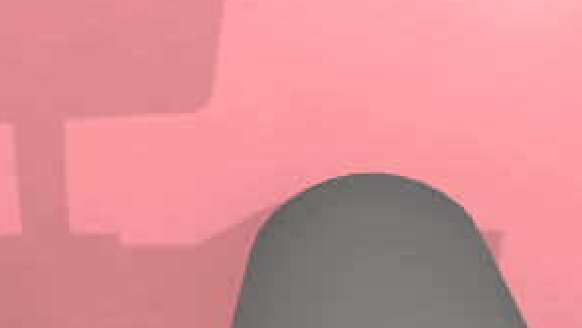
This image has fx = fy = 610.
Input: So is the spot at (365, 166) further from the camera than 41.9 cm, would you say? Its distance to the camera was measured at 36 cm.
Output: no
